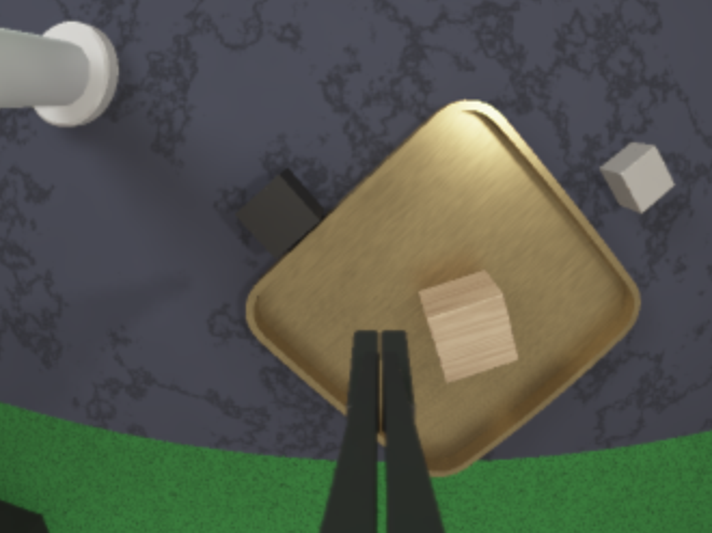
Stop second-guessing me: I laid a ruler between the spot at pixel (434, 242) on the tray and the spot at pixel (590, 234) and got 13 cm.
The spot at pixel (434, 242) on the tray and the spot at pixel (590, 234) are 13 cm apart.
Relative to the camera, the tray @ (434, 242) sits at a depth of 40 cm.
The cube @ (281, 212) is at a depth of 35 cm.
